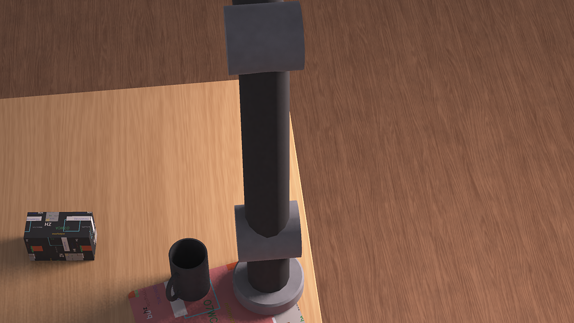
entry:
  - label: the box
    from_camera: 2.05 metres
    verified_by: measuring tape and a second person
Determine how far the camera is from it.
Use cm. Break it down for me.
Depth = 205.0 cm (as stated)
No estimate is needed, so the answer is 205.0 cm.
